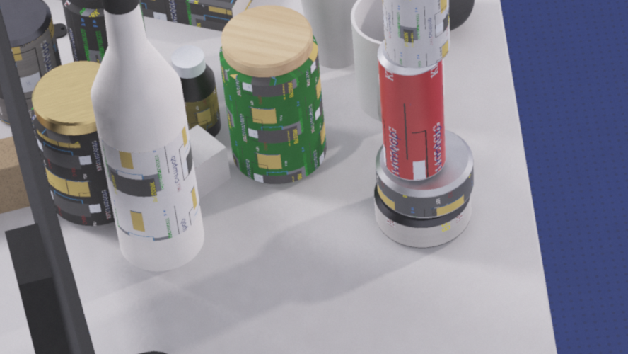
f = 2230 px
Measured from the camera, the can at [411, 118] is 186 centimetres away.
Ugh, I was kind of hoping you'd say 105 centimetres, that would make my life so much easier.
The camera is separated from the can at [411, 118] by 186 centimetres.
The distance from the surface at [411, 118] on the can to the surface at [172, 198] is 22 centimetres.
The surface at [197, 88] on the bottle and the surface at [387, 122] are 22 centimetres apart.
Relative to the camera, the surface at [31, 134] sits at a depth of 146 centimetres.
